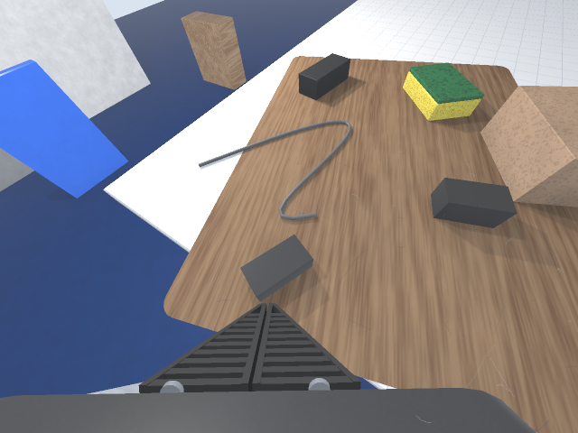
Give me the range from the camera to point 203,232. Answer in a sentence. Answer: I'd say 0.26 m.
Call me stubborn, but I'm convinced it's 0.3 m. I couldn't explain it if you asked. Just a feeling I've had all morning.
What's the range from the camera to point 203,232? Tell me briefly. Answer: Roughly 0.26 m from the viewpoint.
